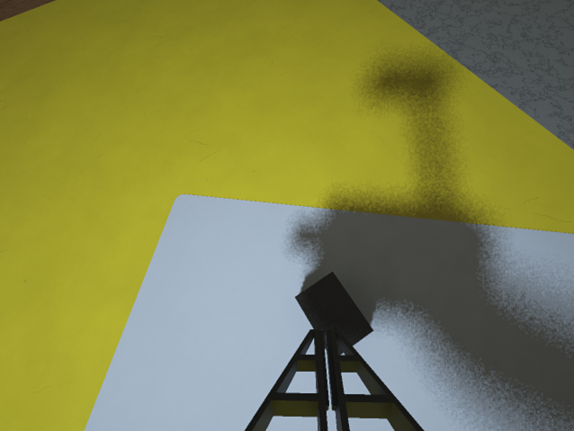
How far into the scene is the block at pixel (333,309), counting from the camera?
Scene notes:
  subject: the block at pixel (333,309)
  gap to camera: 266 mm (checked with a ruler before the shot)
266 mm
